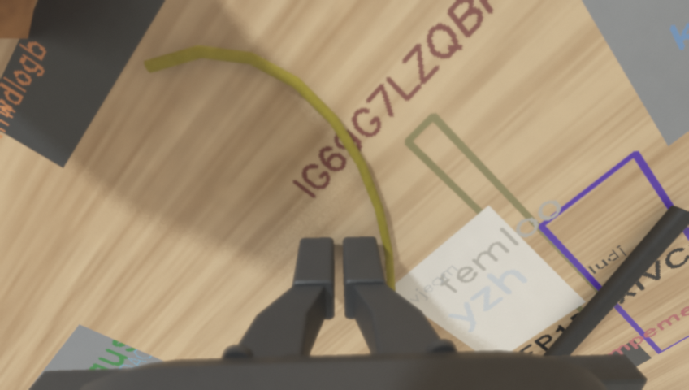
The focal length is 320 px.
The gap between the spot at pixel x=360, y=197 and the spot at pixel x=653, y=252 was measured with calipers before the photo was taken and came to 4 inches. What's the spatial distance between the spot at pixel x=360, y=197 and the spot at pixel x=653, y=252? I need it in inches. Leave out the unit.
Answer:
4
